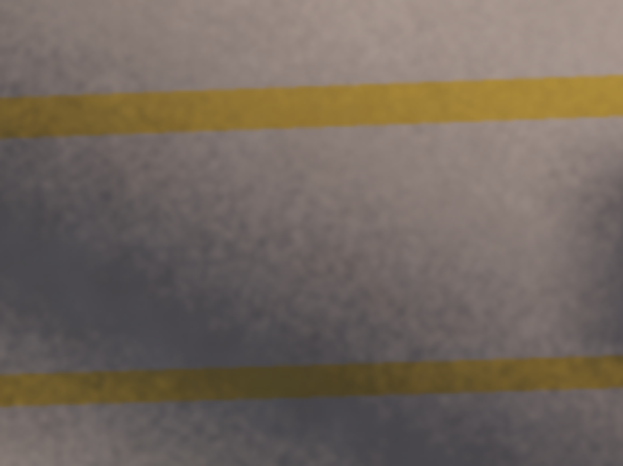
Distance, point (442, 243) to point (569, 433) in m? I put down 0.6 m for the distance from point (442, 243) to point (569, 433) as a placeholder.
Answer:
0.044 m
